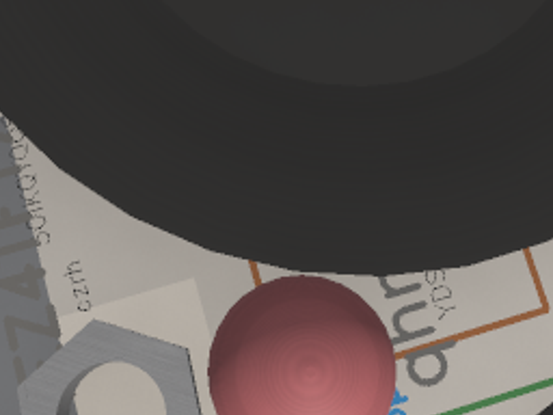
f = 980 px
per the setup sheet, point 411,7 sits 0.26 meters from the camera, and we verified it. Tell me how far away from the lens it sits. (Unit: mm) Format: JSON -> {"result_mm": 260}
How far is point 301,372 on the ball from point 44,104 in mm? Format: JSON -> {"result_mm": 92}
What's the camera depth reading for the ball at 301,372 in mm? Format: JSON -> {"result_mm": 206}
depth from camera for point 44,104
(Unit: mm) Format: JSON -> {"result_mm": 238}
